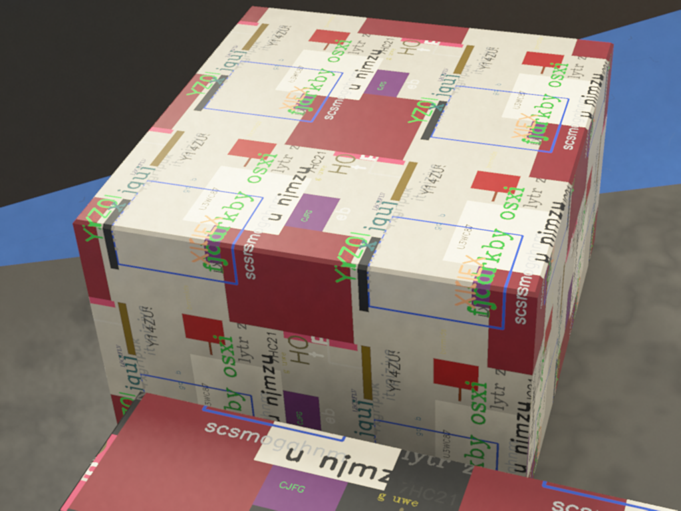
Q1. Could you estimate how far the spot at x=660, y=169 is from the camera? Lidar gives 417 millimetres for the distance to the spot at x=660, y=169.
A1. 417 millimetres.

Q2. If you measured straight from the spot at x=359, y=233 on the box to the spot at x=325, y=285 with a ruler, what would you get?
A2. I get 14 millimetres.

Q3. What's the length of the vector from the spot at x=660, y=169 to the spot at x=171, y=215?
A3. I get 200 millimetres.

